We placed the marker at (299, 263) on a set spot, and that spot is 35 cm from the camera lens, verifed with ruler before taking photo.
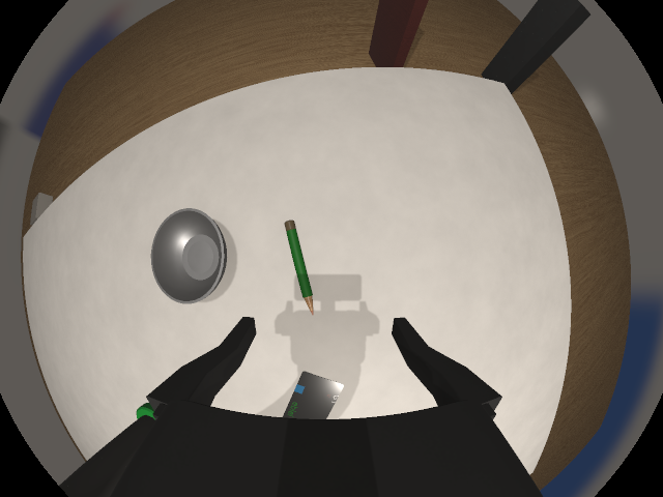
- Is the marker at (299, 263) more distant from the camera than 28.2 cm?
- yes
